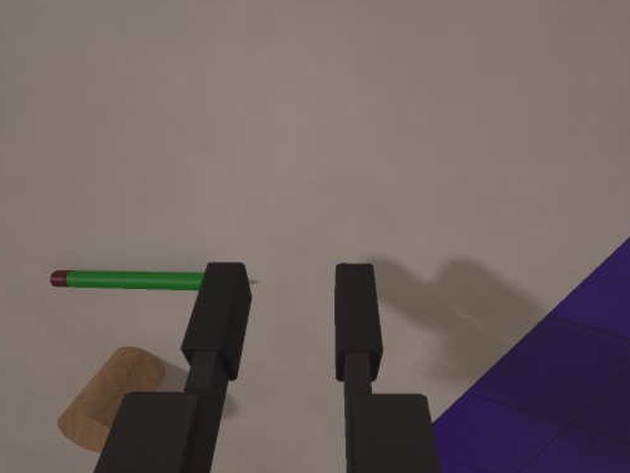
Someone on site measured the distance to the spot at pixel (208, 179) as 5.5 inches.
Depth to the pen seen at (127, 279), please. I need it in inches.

About 6.5 inches

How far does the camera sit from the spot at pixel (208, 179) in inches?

5.5 inches

